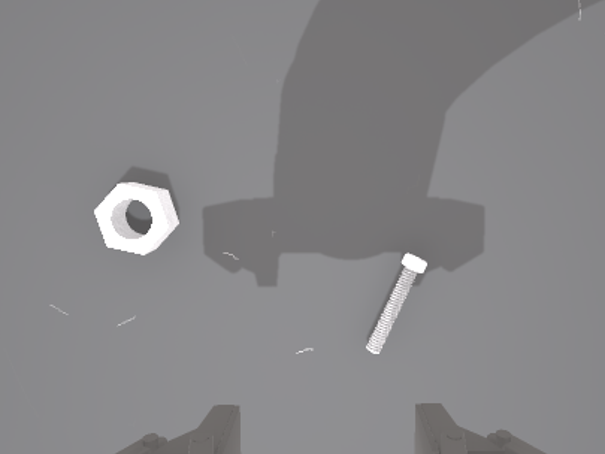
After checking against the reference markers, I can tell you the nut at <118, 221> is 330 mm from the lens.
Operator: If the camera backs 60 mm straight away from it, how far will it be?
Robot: 390 mm.
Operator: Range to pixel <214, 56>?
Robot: 323 mm.
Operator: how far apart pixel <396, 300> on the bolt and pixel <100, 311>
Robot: 214 mm.
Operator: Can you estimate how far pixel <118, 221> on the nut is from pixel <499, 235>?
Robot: 270 mm.
